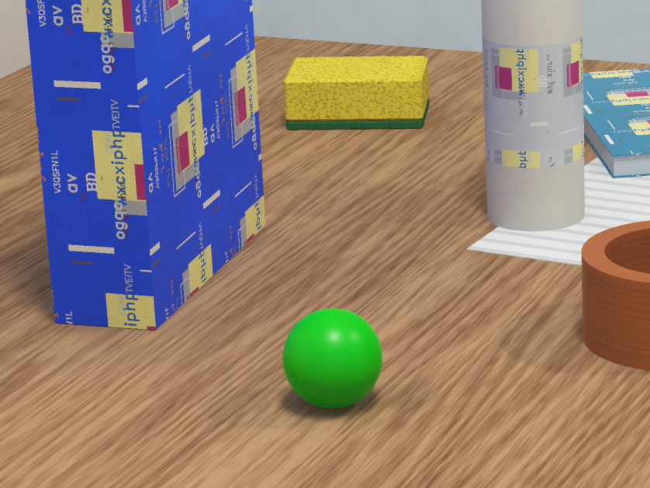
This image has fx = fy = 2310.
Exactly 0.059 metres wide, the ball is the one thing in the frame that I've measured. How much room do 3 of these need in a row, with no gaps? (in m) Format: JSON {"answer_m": 0.177}
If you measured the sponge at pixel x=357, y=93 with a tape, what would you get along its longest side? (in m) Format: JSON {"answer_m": 0.122}
